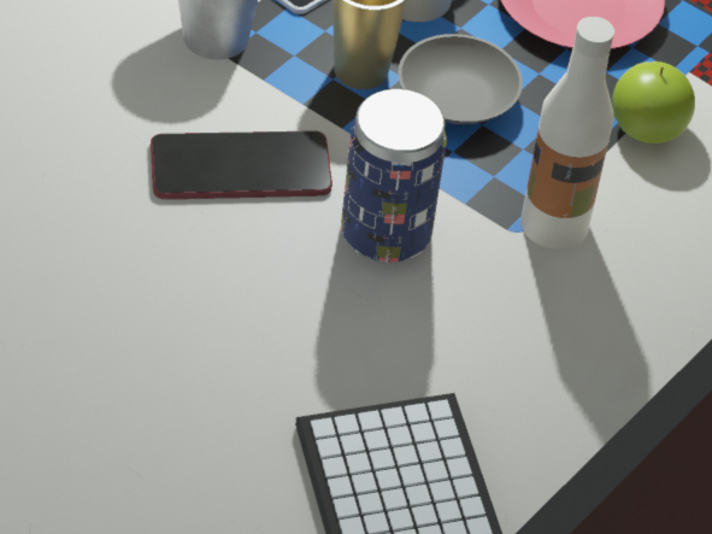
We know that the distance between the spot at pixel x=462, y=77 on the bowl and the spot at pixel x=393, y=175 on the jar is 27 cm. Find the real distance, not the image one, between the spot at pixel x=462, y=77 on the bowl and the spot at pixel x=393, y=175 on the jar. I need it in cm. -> 27 cm
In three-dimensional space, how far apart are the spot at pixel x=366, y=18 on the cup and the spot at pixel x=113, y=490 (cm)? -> 50 cm
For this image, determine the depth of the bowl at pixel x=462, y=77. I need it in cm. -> 206 cm
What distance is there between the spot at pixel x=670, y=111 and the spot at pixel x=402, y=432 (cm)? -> 42 cm
